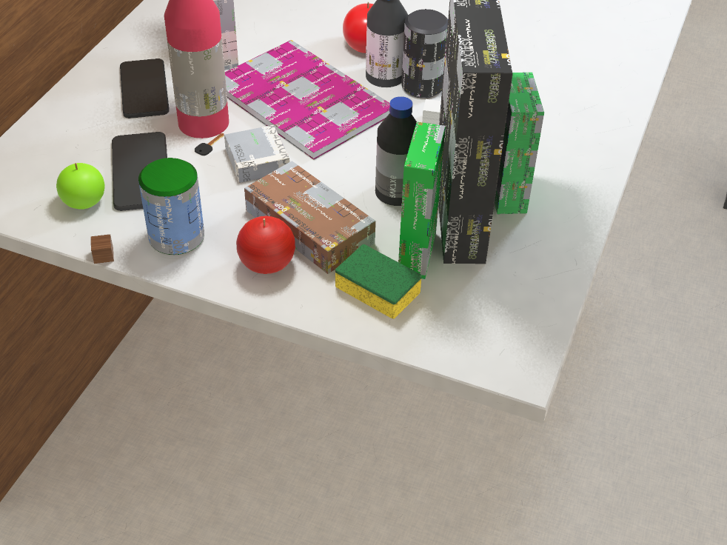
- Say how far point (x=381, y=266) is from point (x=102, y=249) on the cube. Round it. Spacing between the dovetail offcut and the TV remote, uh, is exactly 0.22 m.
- 0.4 m
